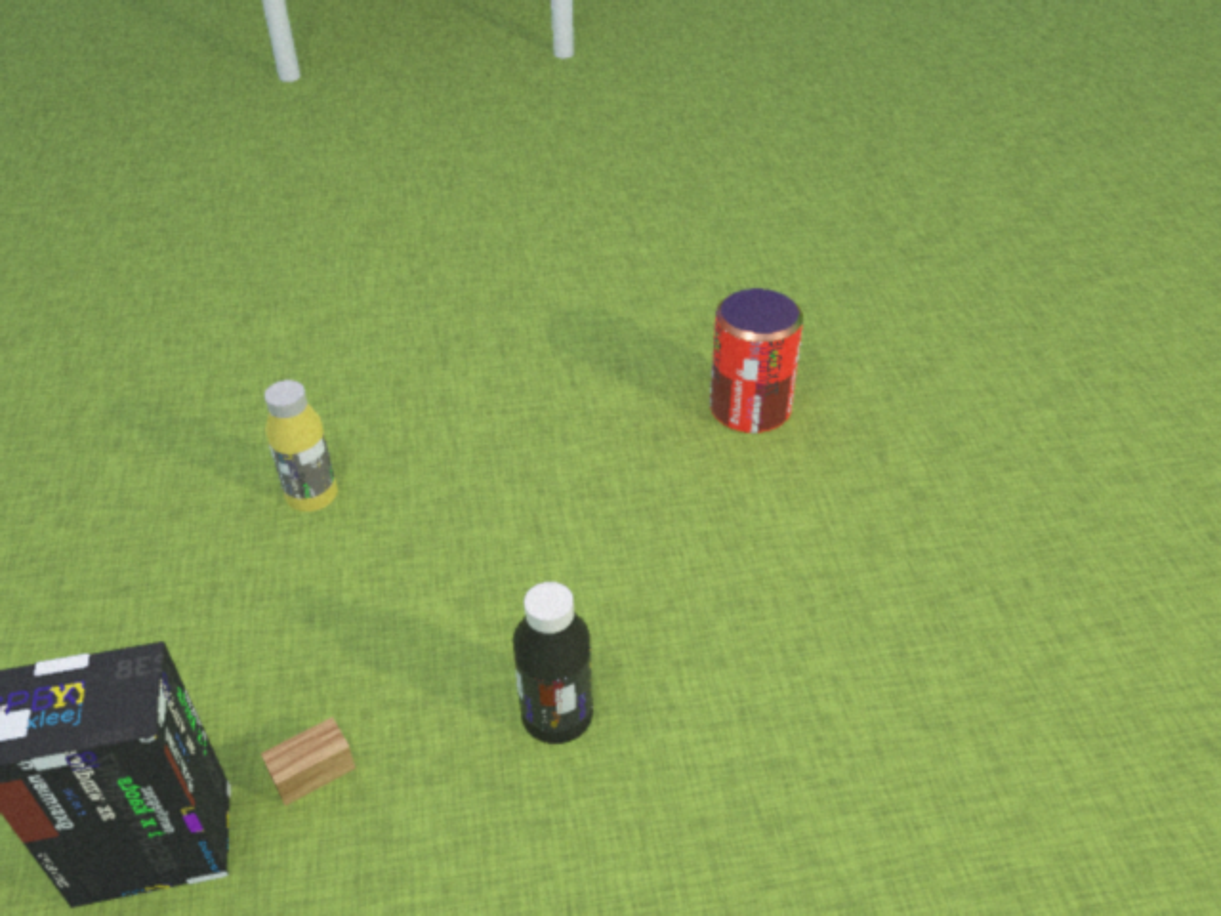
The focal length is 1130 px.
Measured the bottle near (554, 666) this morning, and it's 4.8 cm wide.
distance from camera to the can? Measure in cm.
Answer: About 94.6 cm
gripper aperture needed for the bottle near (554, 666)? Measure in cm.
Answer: 4.8 cm
